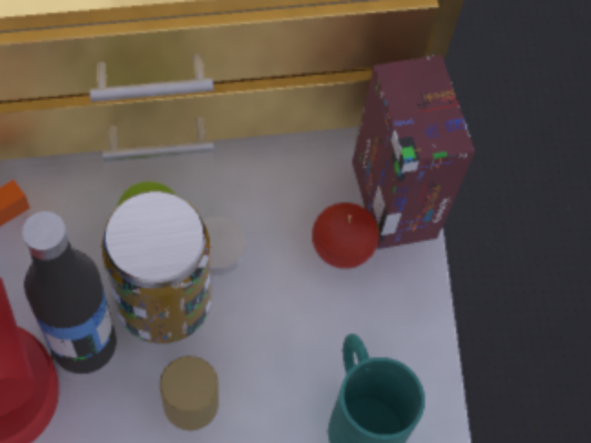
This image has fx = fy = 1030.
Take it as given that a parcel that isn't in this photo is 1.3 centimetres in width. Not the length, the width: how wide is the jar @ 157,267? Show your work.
Distance from the camera ≈ 83.5 cm
Edge pixels: (107, 271), (211, 264)
Size in the image = √((211 - 107)² + (271 - 264)²) = 104 px
Physical size = distance from the camera × size in the image / focal length = 83.5 × 104 / 1030 = 8.4 cm
